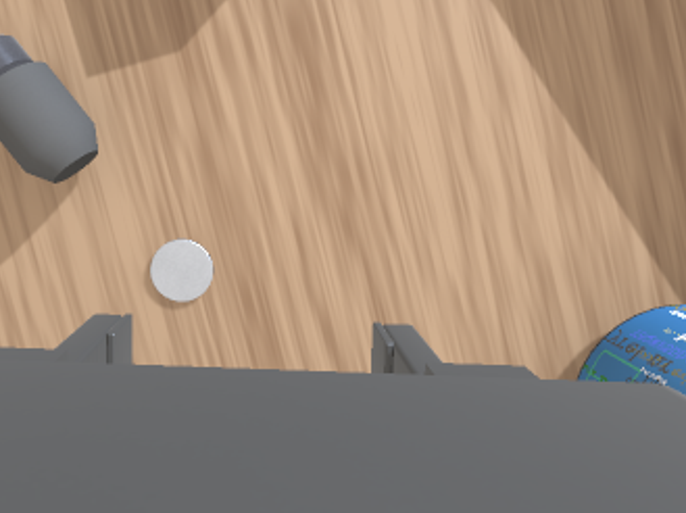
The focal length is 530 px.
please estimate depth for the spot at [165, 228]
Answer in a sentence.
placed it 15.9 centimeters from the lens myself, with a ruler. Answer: Measured from the camera, the spot at [165, 228] is 15.9 centimeters away.
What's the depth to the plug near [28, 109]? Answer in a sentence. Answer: The distance from the camera to the plug near [28, 109] is 12.6 centimeters.
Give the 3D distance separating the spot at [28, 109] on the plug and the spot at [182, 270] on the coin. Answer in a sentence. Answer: Between the spot at [28, 109] on the plug and the spot at [182, 270] on the coin, the distance is 6.4 centimeters.
